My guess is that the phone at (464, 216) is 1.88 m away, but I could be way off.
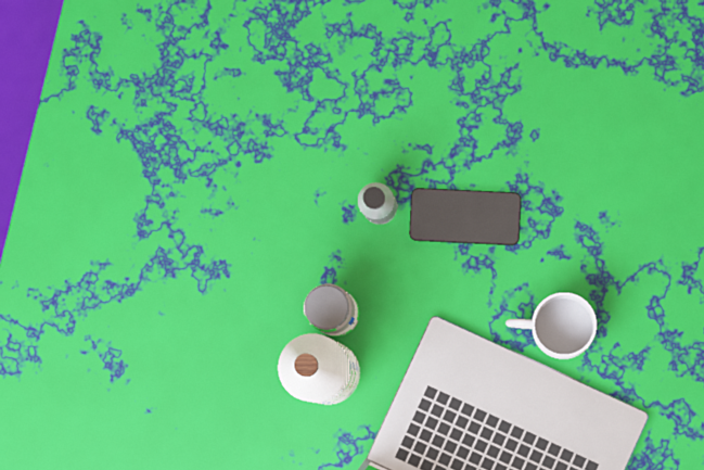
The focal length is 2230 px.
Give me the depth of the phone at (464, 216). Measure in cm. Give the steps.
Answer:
True size ≈ 7.4 cm
Opposite edges: (464, 242), (466, 190)
Size in pixels = √((466 - 464)² + (242 - 190)²) = 52 px
Distance from the camera = focal length · true size / size in pixels = 2230 · 7.4 / 52 = 317.3 cm
